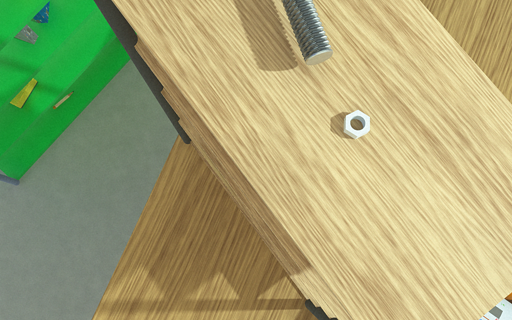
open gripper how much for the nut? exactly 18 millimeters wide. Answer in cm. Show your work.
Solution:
Actual size = 1.8 cm (as stated)
So the width is 1.8 cm.
